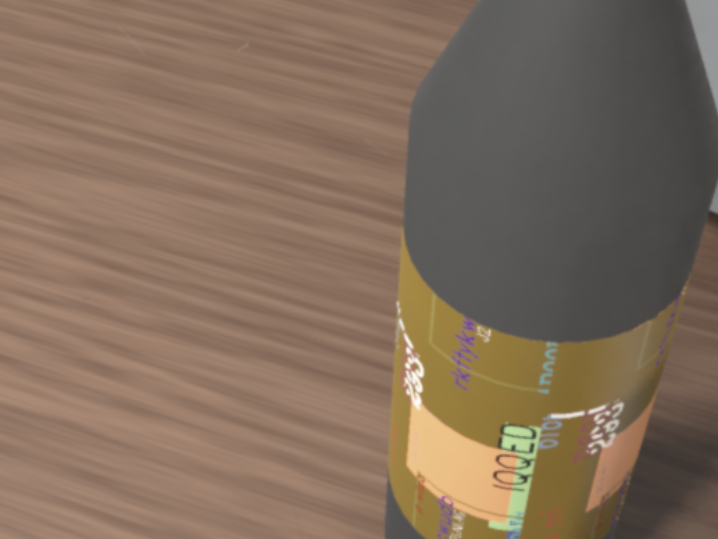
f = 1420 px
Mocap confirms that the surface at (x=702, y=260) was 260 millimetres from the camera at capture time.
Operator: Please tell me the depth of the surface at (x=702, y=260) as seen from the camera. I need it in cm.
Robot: 26 cm.
